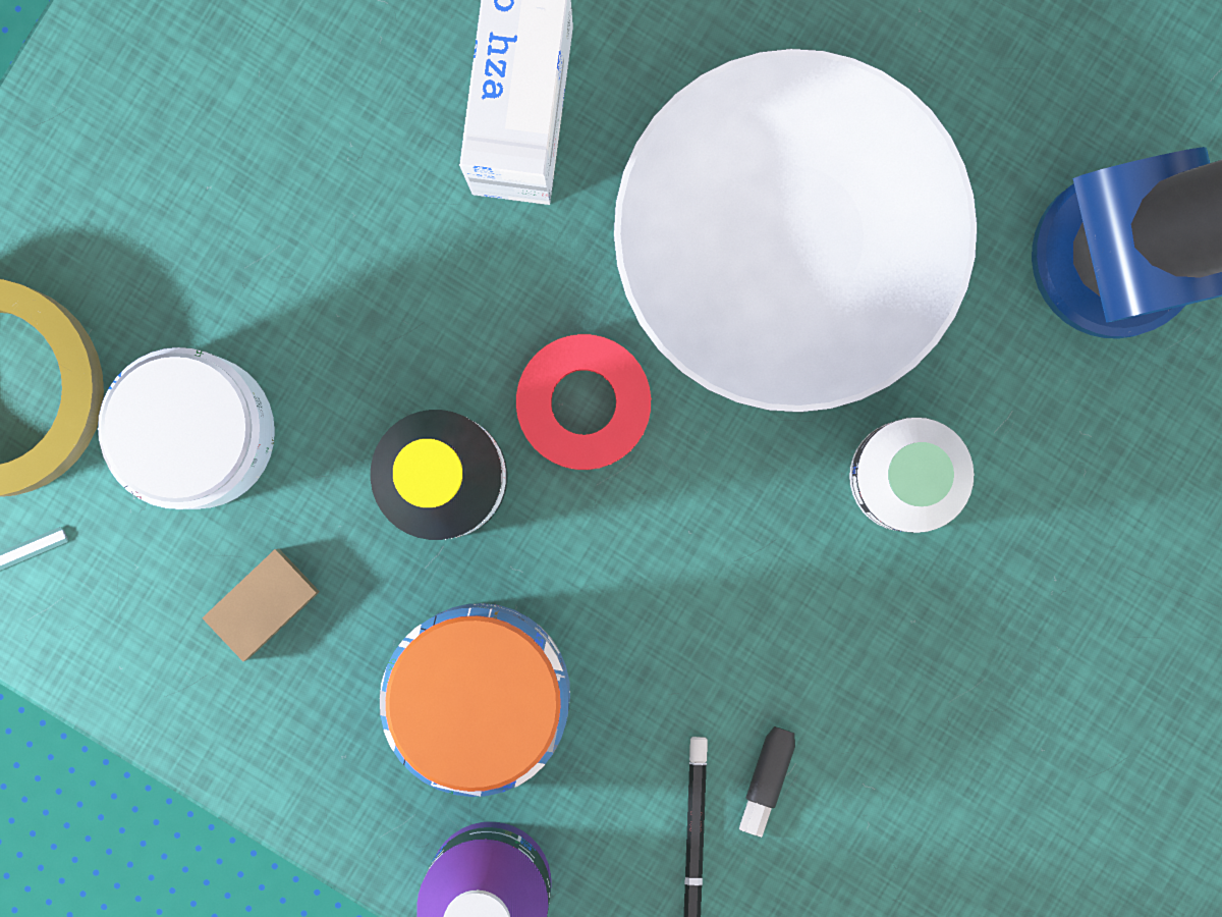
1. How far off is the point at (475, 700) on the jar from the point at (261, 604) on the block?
approx. 0.5 ft
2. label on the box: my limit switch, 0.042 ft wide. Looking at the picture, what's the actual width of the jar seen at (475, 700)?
approx. 0.3 ft
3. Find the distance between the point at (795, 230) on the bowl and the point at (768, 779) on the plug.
approx. 0.9 ft
